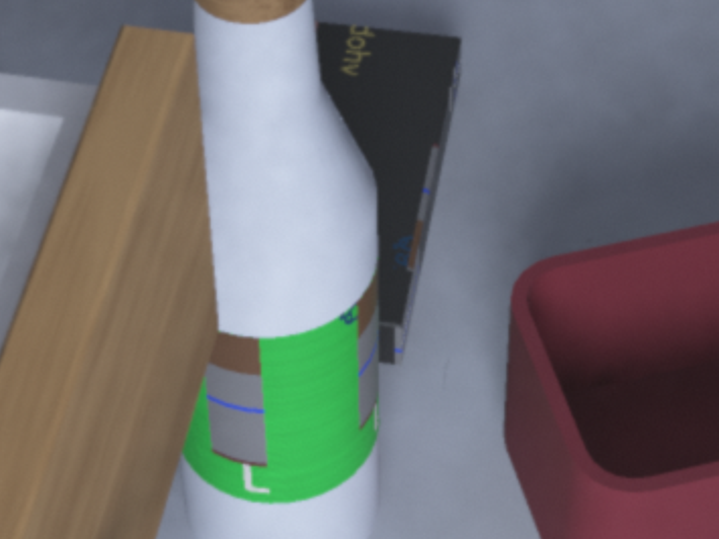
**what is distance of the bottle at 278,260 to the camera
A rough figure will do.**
64 cm.

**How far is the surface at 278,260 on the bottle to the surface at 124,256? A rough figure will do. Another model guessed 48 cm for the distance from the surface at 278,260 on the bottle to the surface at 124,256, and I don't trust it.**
27 cm.

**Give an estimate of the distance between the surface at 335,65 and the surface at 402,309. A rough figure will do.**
11 cm.

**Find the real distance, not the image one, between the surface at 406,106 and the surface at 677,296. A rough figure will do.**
13 cm.

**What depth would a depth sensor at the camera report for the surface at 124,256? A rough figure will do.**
36 cm.

